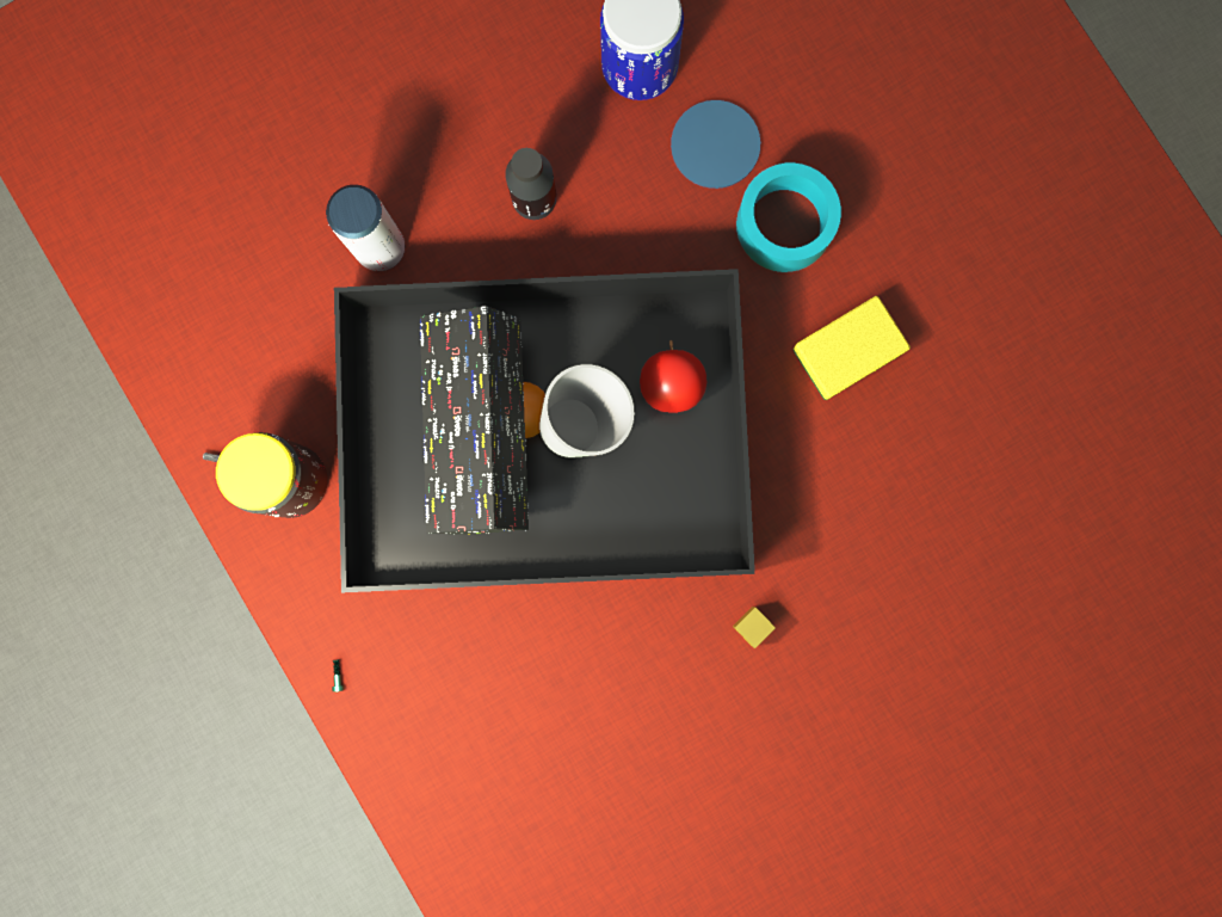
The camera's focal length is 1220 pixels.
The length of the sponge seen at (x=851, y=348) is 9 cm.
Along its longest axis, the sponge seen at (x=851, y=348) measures 9 cm.
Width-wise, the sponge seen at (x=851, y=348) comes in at 5.6 cm.
